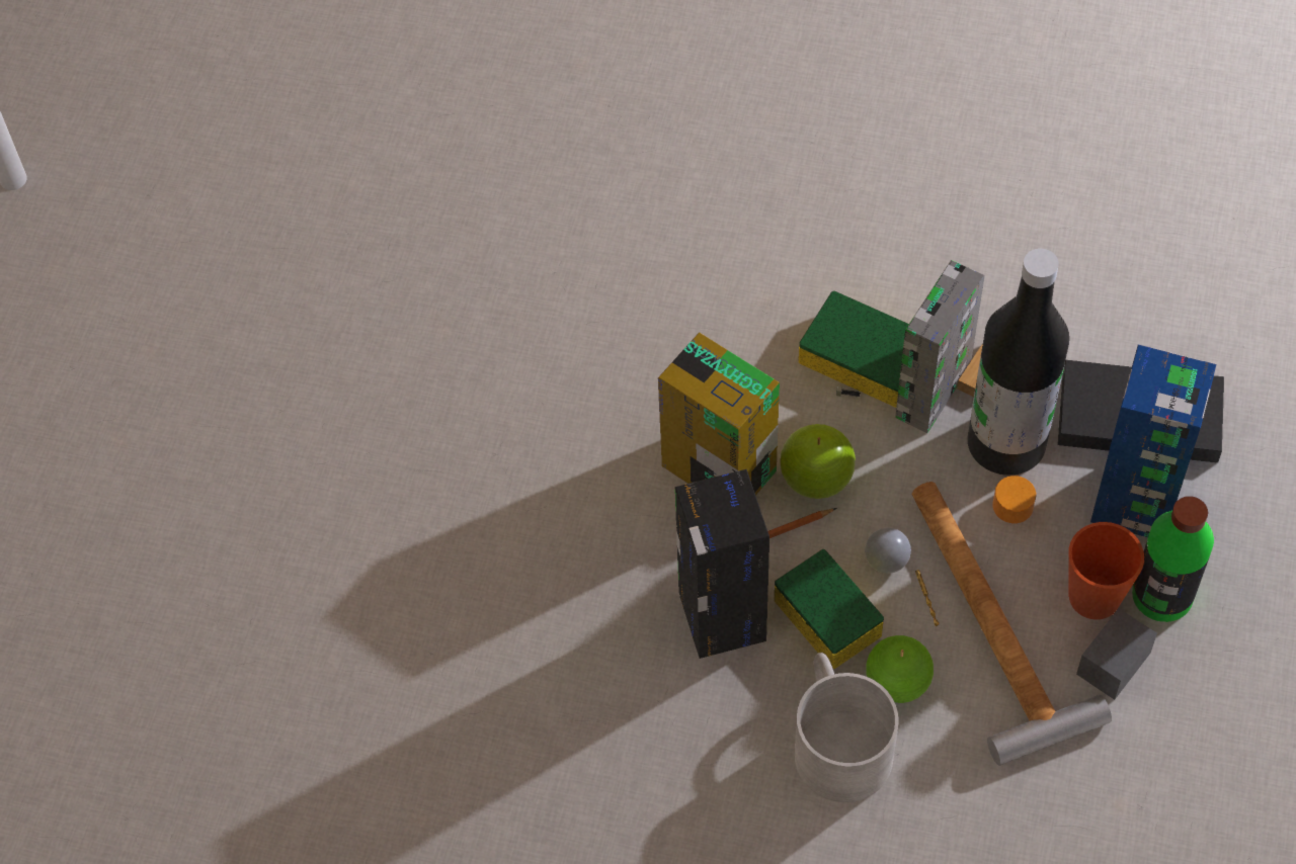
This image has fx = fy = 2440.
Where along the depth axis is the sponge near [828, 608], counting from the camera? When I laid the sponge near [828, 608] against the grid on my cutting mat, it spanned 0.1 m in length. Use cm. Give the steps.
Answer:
True size ~ 10.0 cm (your figure)
Edge pixels: (793, 567), (862, 648)
Apparent size = sqrt((862 - 793)**2 + (648 - 567)**2) = 106 px
Distance = focal length * true size / apparent size = 2440 * 10.0 / 106 = 230.2 cm
